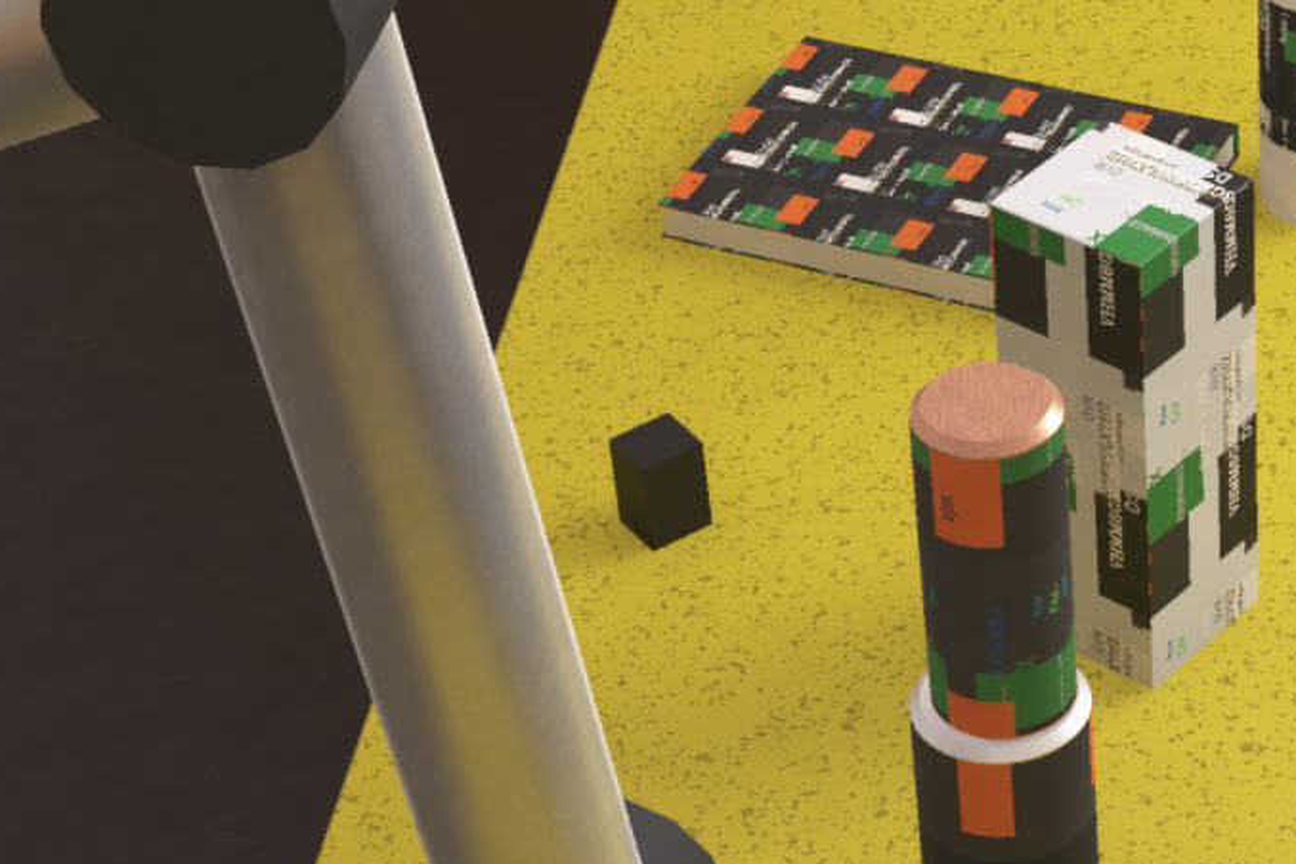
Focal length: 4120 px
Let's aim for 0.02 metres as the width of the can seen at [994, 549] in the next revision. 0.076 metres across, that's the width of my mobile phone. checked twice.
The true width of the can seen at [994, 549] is 0.05 metres.
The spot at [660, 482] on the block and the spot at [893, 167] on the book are 0.27 metres apart.
